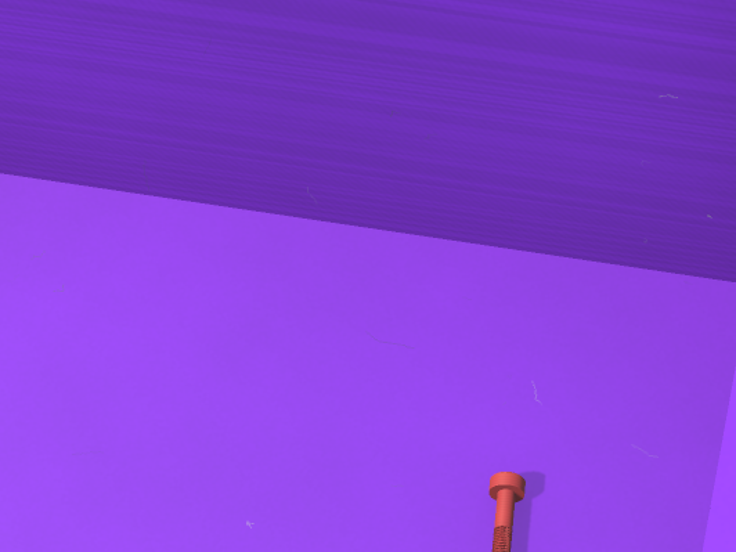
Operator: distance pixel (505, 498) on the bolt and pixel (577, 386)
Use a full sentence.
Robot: The segment joining pixel (505, 498) on the bolt and pixel (577, 386) has a length of 27 mm.
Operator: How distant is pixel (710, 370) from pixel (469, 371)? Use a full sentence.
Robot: A straight line from pixel (469, 371) to pixel (710, 370) would be 39 mm long.
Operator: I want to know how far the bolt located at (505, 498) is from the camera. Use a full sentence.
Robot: The distance between the lens and the bolt located at (505, 498) is 922 mm.
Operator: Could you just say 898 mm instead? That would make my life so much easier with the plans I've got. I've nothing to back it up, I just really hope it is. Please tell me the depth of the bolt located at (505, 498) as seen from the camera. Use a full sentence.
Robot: The distance from the camera to the bolt located at (505, 498) is 922 mm.
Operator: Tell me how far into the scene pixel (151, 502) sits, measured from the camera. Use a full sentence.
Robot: The depth of pixel (151, 502) is 927 mm.
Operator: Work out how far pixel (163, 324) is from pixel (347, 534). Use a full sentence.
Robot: The vector from pixel (163, 324) to pixel (347, 534) has a length of 50 mm.
